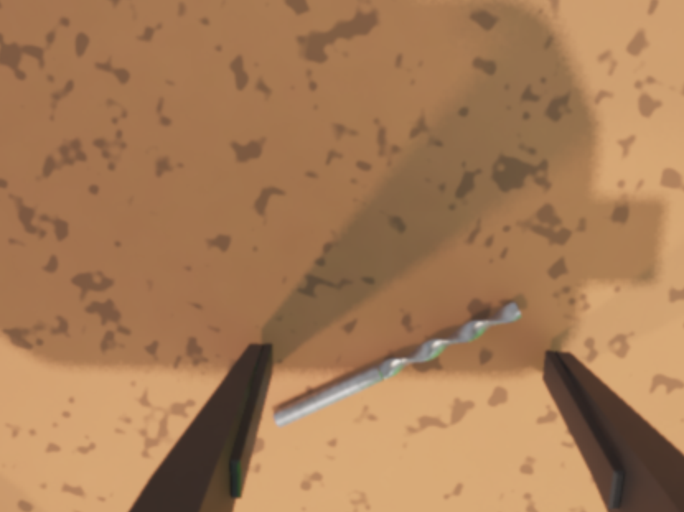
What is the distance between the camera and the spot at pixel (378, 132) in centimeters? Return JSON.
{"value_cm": 12.2}

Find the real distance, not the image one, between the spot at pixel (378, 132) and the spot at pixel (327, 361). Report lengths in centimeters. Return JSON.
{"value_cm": 4.3}

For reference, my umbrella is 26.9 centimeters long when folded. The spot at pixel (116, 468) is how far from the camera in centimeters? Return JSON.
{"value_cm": 14.2}

